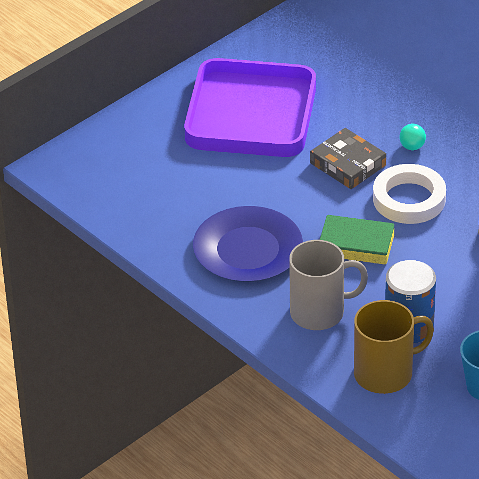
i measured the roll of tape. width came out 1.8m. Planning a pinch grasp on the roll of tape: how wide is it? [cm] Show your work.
1.8m can't be right, so I'll go by the picture.
Distance ~ 395.5 cm
Edge pixels: (373, 193), (445, 193)
Apparent span = 445 - 373 = 72 px
Focal length ~ 2510 px
Physical span = distance * apparent span / focal length = 395.5 * 72 / 2510 = 11.3 cm
